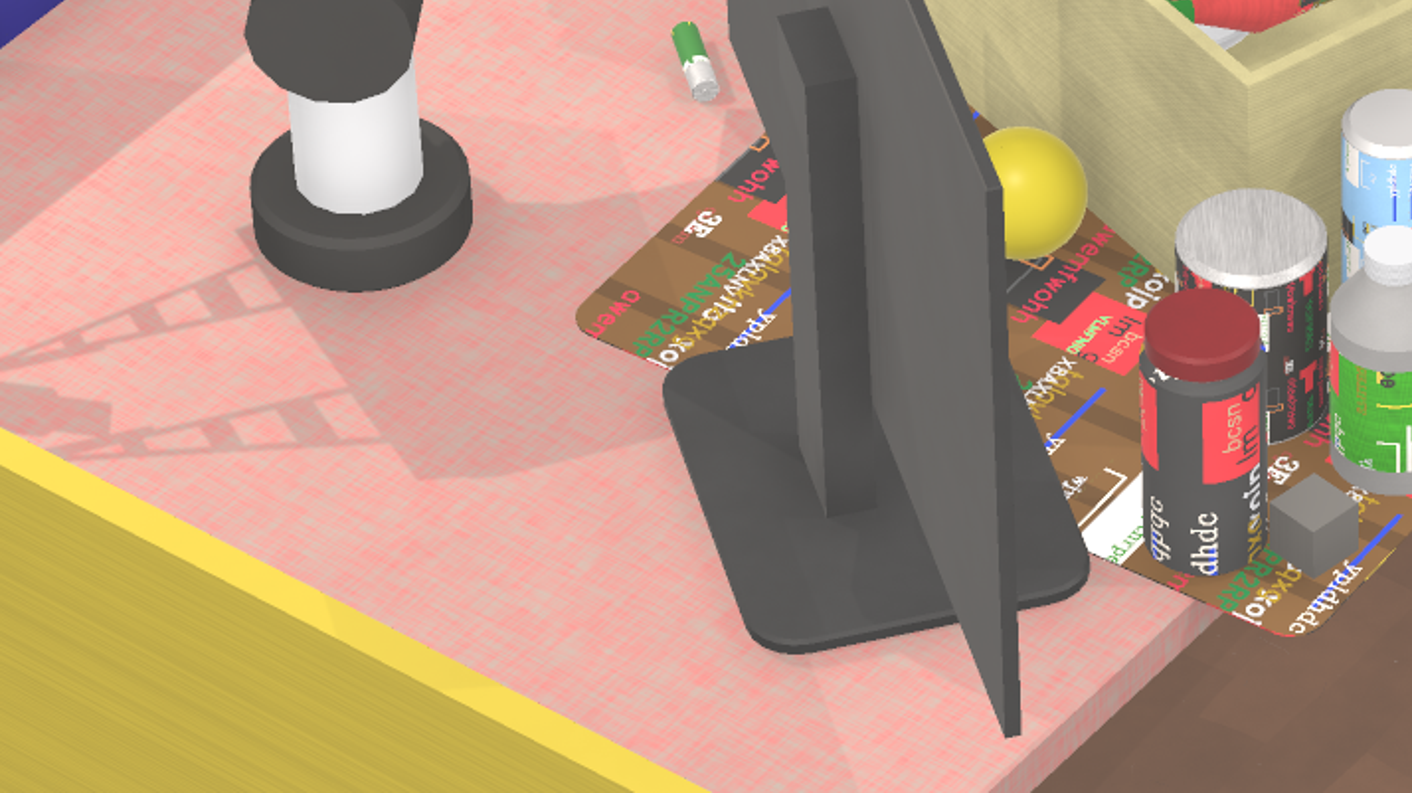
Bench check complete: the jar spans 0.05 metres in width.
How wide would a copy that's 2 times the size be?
0.1 metres
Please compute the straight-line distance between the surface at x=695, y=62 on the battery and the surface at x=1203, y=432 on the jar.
about 0.4 metres
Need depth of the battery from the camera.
about 4.1 metres
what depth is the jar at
about 3.8 metres
